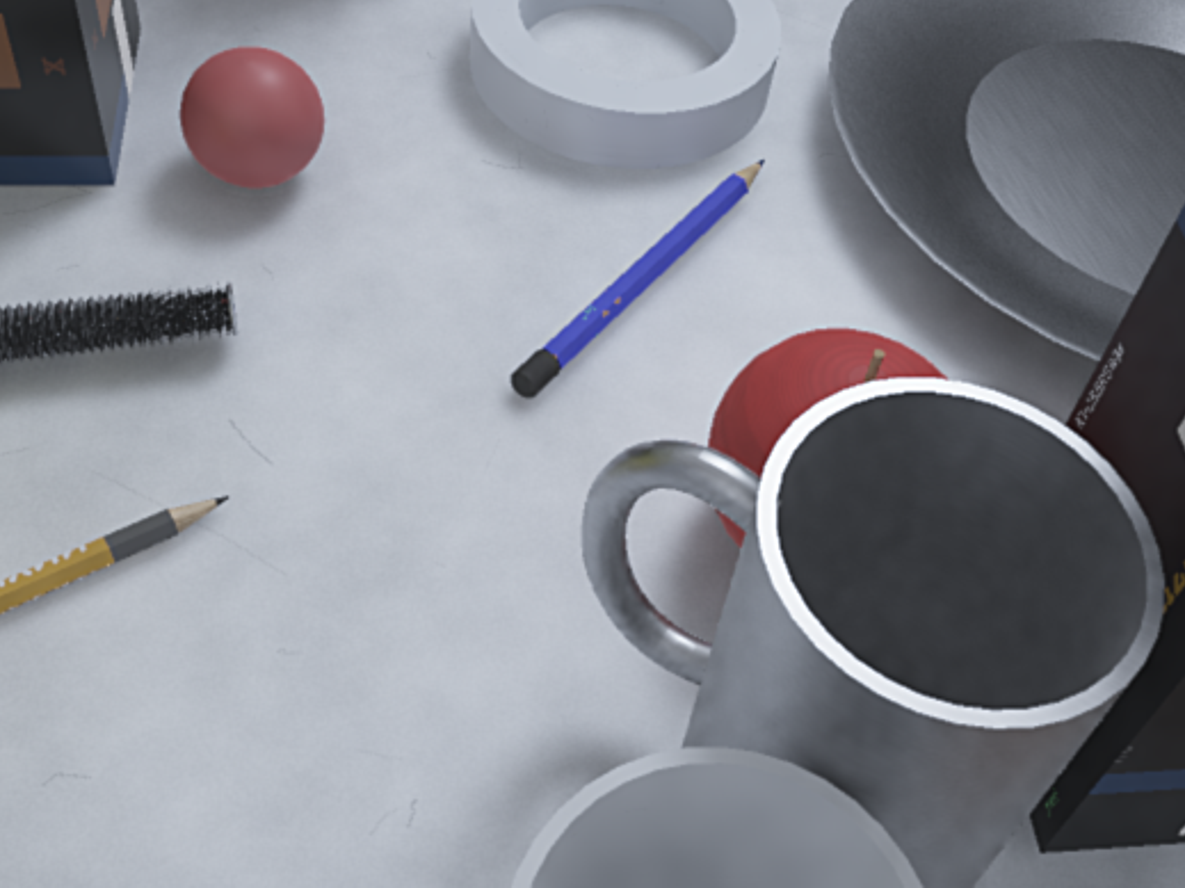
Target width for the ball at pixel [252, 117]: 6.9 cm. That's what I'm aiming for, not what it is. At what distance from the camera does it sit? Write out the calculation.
Physical span ≈ 4.1 cm
Endpoints: (181, 116), (323, 116)
Apparent span = 323 - 181 = 142 px
Focal length ≈ 1420 px
Depth = focal length · physical span / apparent span = 1420 · 4.1 / 142 = 41.0 cm
